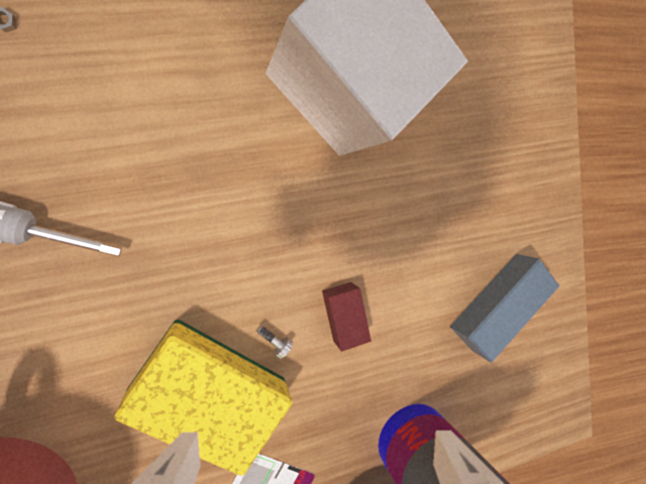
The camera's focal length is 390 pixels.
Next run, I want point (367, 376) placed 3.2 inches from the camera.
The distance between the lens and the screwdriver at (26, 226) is 8.1 inches.
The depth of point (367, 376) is 11.3 inches.
